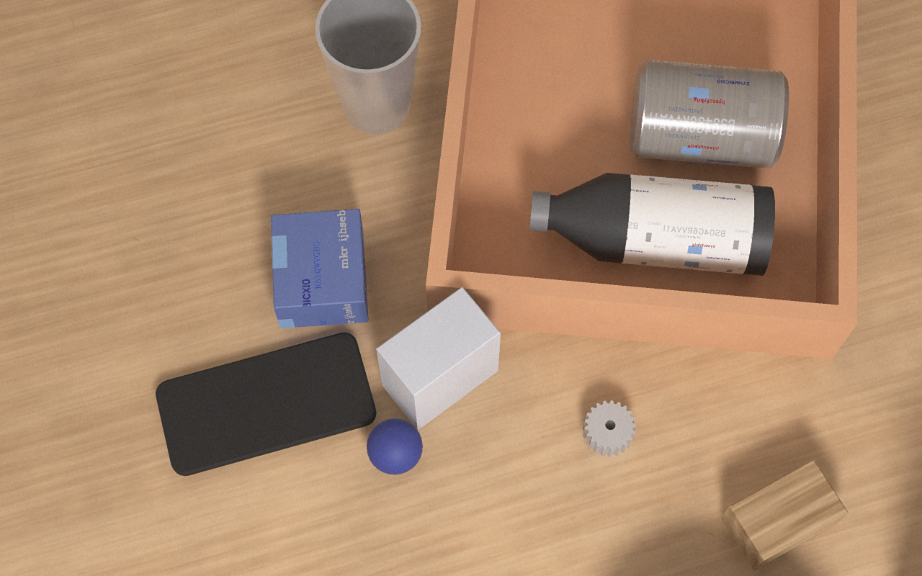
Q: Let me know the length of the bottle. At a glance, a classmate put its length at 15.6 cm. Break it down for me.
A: Distance ≈ 105.9 cm
Opposite edges: (531, 210), (773, 232)
Size in pixels = √((773 - 531)² + (232 - 210)²) = 243 px
Focal length ≈ 1460 px
Physical size = distance × size in pixels / focal length = 105.9 × 243 / 1460 = 17.6 cm
